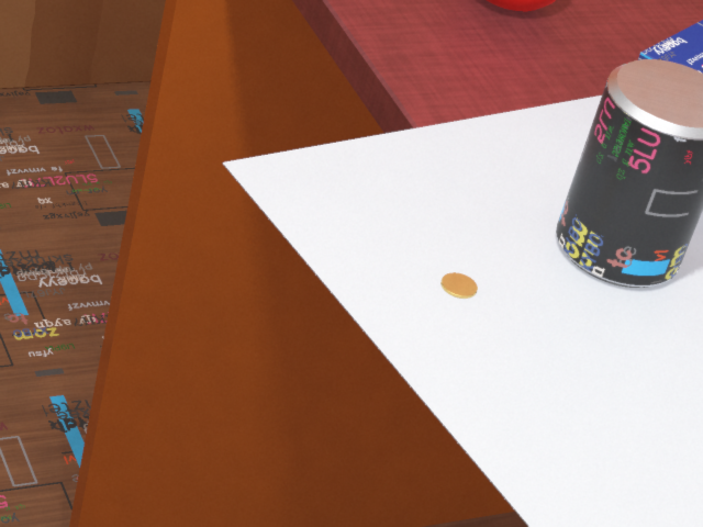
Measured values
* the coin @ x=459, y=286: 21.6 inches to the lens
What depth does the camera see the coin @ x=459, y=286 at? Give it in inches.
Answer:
21.6 inches
